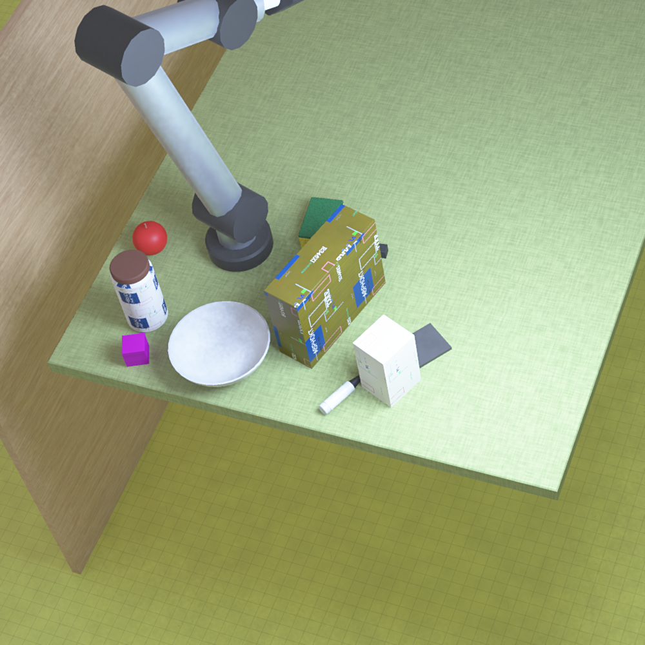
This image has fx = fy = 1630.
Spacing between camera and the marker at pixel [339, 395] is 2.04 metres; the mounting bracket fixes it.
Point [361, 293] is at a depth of 2.11 metres.
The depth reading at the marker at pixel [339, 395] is 2.04 metres.
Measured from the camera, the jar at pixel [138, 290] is 2.09 metres away.
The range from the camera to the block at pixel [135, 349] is 2.11 metres.
